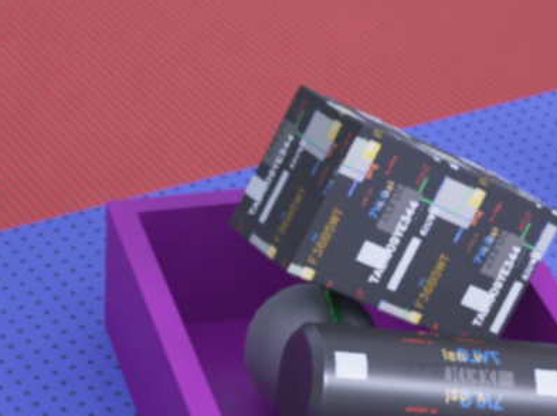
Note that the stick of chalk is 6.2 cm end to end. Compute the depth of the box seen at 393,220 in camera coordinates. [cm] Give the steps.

True span: about 14.0 cm
Opposite edges: (261, 162), (527, 284)
Apparent span = sqrt((527 - 261)^2 + (284 - 162)^2) = 293 px
Focal length: about 2450 px
Depth = focal length * true span / apparent span = 2450 * 14.0 / 293 = 117.1 cm
